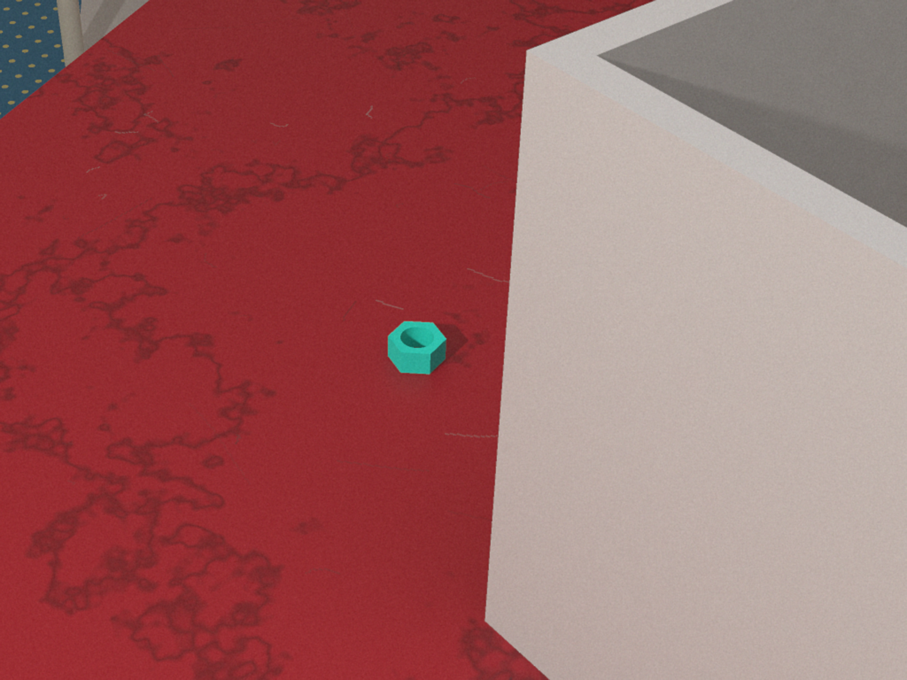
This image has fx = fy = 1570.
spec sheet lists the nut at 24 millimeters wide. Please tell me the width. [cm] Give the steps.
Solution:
True size = 2.4 cm, as given
No estimate is needed, so the answer is 2.4 cm.
